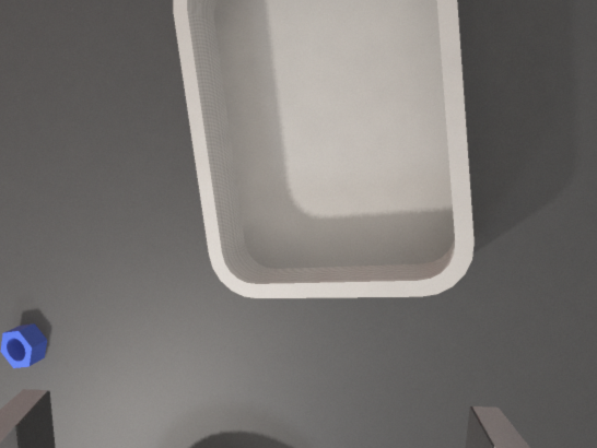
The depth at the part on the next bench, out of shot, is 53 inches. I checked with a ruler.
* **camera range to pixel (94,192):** 11.8 inches
